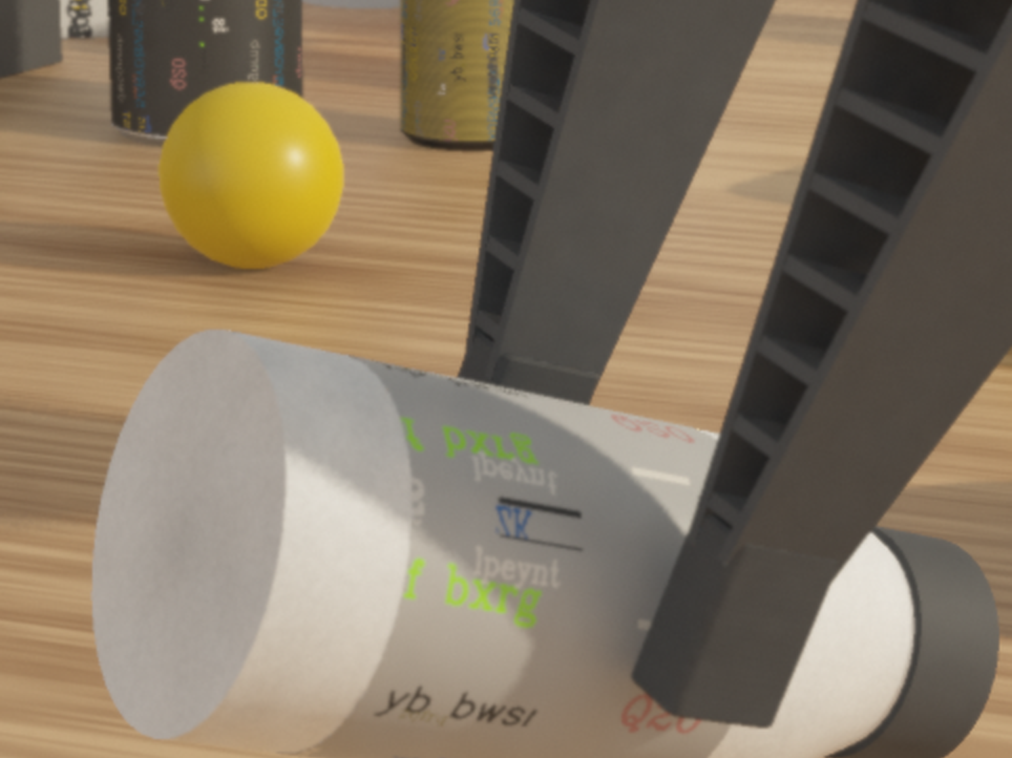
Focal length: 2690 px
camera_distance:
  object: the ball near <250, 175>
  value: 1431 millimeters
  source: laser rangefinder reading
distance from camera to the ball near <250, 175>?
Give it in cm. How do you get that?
Distance ~ 143.1 cm (given)
So the depth is 143.1 cm.
